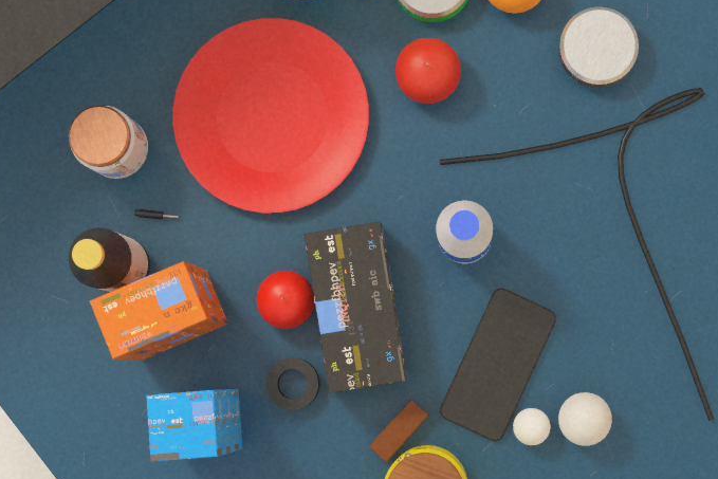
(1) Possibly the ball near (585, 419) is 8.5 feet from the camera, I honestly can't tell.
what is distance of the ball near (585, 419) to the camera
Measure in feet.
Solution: 6.5 feet.
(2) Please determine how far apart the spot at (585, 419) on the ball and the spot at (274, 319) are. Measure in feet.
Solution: 1.1 feet.
